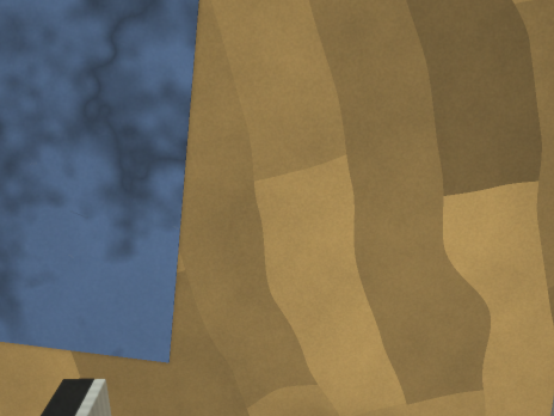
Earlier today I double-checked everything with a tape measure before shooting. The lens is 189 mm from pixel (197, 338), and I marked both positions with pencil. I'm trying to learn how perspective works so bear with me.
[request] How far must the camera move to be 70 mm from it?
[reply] 119 mm
